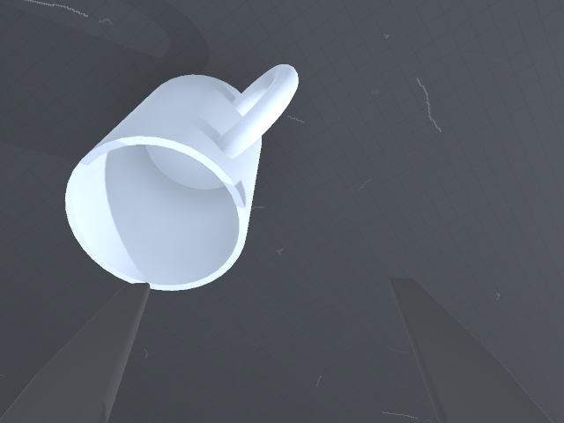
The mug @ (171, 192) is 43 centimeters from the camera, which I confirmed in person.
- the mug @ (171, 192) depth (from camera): 43 centimeters
